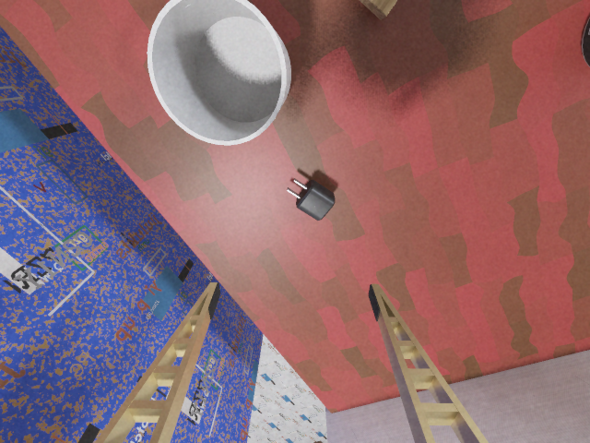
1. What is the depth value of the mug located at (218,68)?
0.247m
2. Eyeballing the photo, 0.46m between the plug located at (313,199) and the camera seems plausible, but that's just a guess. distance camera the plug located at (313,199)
0.28m
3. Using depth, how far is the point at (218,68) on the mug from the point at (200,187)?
0.122m
